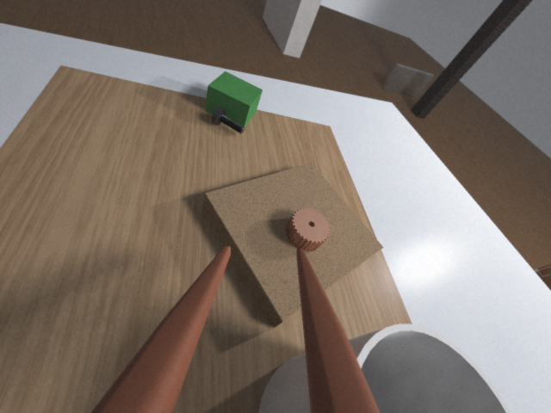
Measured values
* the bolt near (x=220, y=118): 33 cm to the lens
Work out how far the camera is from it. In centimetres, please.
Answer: 33
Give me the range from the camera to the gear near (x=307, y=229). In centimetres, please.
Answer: 23
